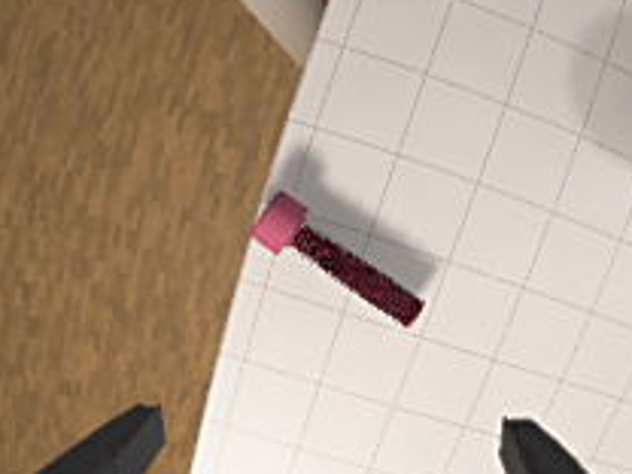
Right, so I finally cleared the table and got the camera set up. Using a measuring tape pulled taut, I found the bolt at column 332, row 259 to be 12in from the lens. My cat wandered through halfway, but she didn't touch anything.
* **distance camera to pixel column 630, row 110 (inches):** 11.7
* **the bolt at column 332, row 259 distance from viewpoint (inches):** 12
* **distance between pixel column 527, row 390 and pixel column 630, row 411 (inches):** 3.1
